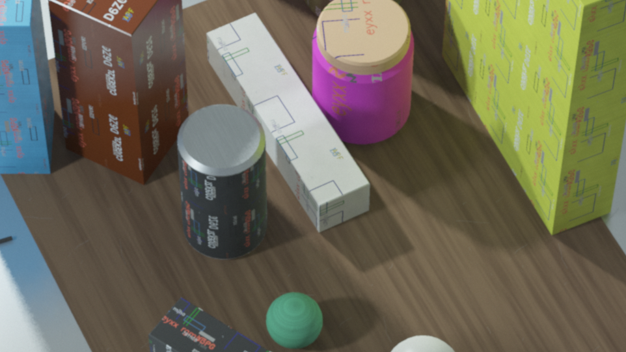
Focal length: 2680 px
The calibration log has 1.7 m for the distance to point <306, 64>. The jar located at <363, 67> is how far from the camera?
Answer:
Roughly 1.6 m.
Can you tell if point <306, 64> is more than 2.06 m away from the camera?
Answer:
No.
